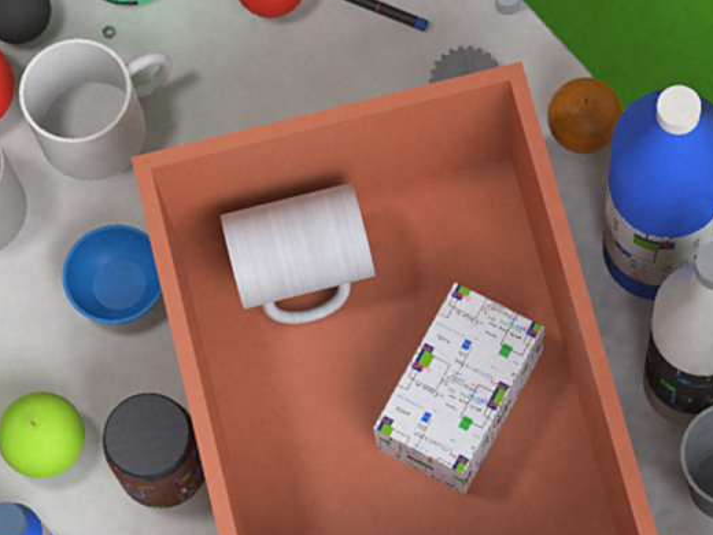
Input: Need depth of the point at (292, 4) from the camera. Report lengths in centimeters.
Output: 214 cm
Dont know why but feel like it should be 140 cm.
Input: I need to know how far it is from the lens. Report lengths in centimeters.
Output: 214 cm
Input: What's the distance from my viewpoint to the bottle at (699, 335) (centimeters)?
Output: 185 cm
